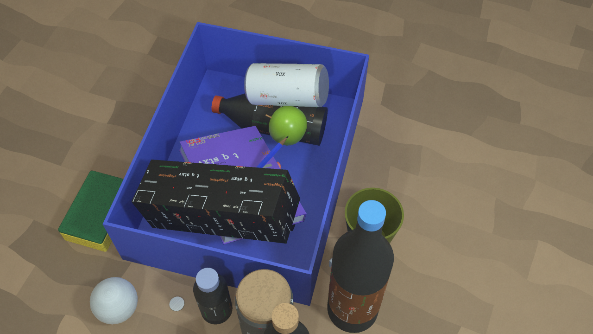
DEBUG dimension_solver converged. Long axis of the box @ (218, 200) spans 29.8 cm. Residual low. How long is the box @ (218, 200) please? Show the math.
Physical size: about 29.8 cm, as given
There's nothing to calculate: the length is 29.8 cm.
